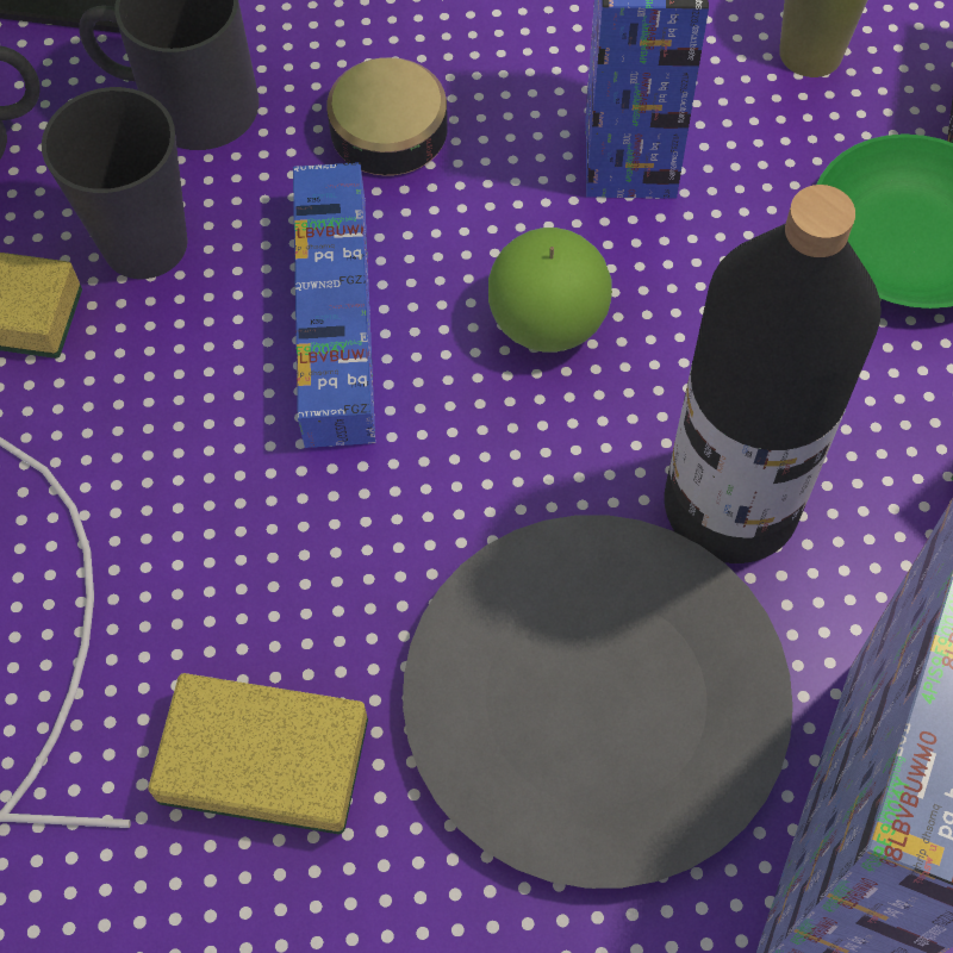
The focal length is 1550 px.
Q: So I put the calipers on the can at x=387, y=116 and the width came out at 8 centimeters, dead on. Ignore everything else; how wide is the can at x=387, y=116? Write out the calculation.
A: True size ≈ 8.0 cm (from the question)
There's nothing to calculate: the width is 8.0 cm.
